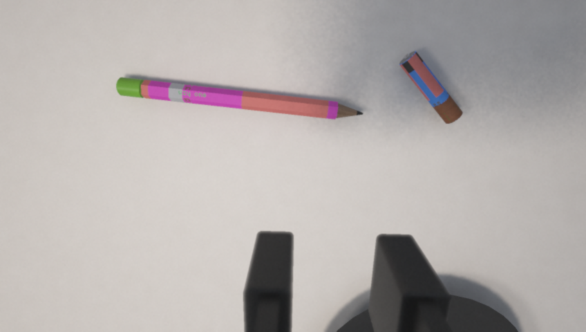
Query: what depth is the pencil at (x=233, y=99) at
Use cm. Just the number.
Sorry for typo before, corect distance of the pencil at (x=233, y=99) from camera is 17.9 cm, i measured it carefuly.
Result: 17.9
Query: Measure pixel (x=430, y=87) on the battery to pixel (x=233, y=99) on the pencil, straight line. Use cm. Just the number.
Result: 10.7
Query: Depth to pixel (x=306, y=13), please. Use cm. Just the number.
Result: 17.5
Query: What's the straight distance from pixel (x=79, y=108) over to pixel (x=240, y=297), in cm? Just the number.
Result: 15.6
